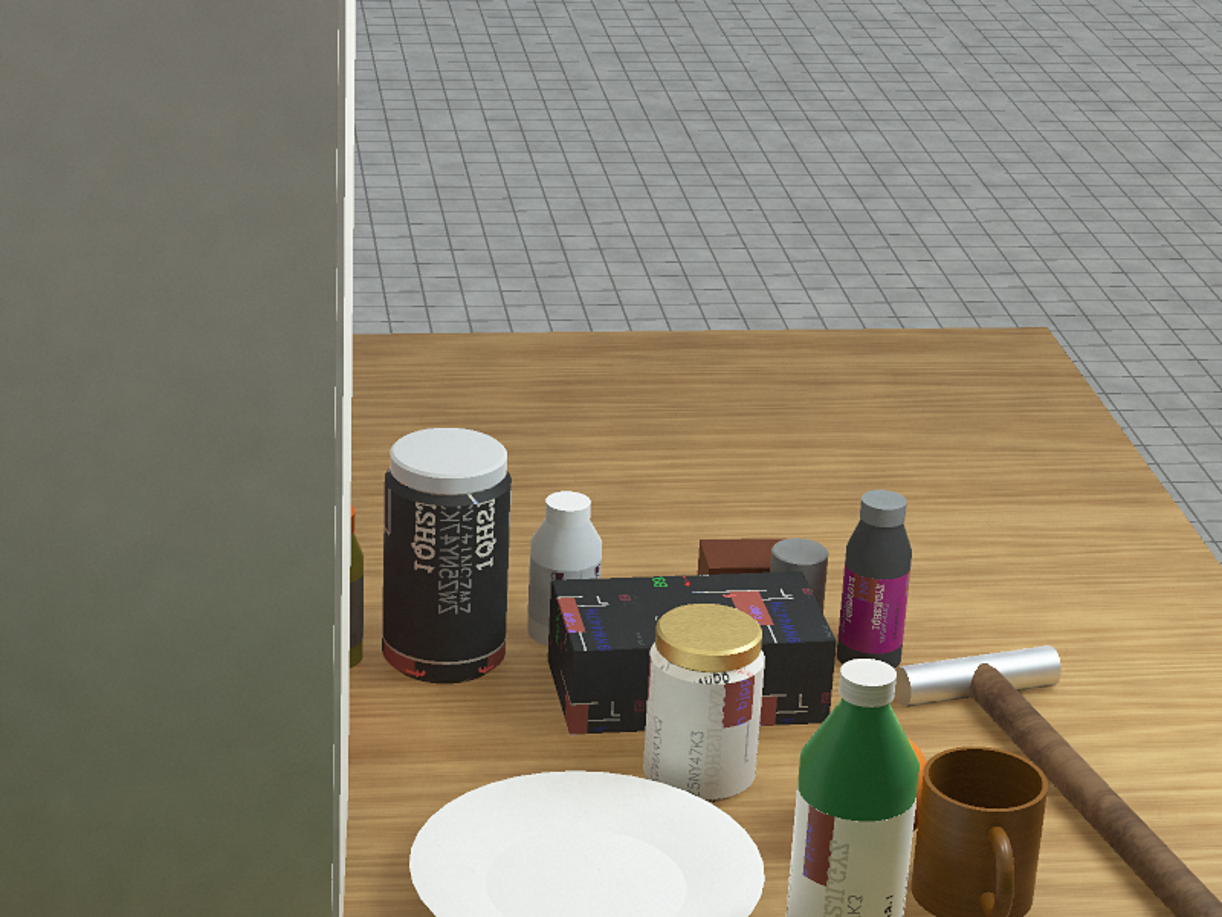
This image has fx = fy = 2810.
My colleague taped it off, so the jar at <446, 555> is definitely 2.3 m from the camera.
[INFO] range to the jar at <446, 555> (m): 2.3
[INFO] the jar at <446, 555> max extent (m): 0.2
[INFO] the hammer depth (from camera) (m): 2.2
